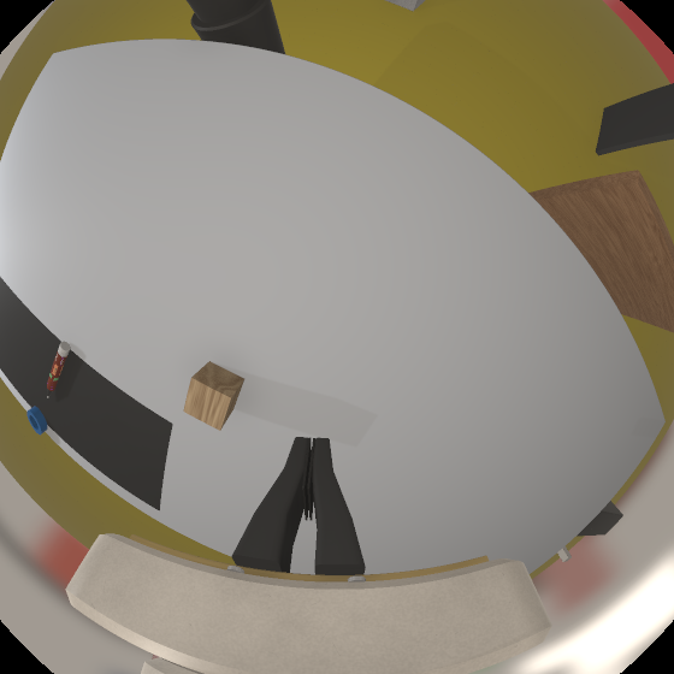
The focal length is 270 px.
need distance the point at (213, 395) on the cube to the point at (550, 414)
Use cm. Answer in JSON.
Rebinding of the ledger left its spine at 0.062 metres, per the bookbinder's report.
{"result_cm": 38.5}

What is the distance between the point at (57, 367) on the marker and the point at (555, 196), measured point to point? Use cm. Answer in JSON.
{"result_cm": 128.2}

